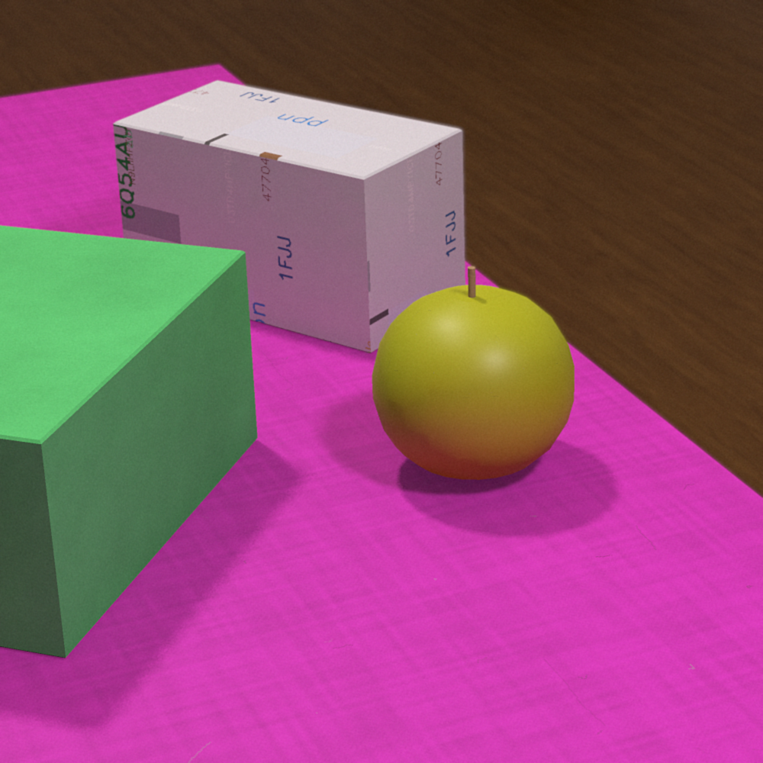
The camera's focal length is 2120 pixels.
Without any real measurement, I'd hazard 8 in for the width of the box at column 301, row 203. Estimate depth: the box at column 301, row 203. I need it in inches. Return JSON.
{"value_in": 31}

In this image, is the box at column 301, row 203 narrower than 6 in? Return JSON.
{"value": true}

